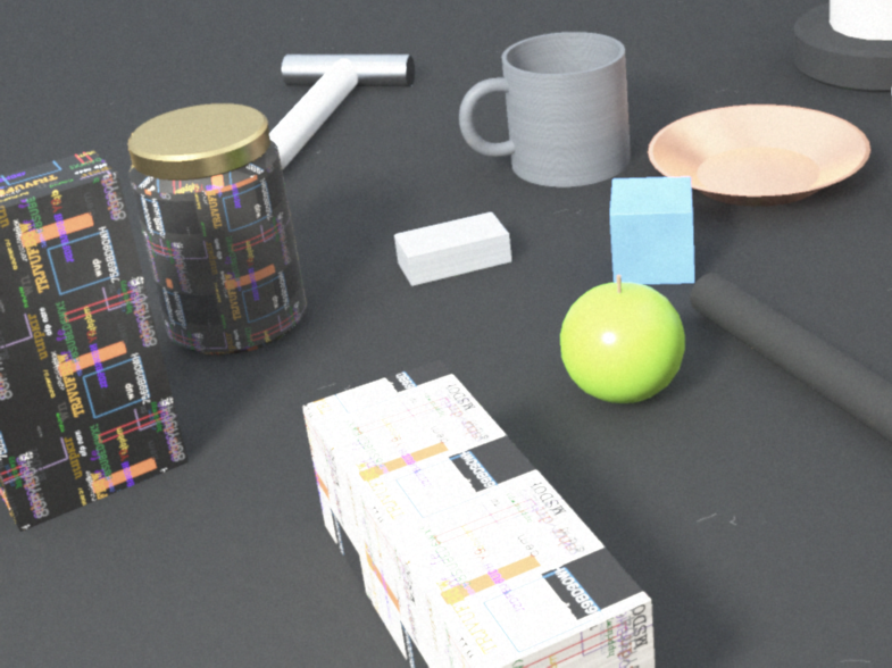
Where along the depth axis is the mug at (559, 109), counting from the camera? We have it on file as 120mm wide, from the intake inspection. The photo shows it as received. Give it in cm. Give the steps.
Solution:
Real span = 12.0 cm (given)
Edges: (459, 114), (627, 106)
Span in the image = sqrt((627 - 459)^2 + (114 - 106)^2) = 168 px
Focal length: about 1360 px
Distance from the camera = focal length * real span / span in the image = 1360 * 12.0 / 168 = 97.1 cm
